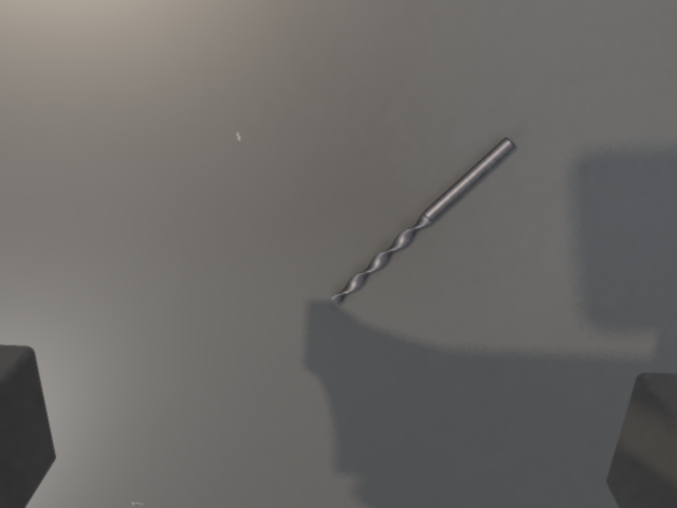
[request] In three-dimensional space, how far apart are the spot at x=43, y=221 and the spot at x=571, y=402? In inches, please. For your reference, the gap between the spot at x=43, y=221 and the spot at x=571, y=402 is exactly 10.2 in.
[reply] 10.2 in
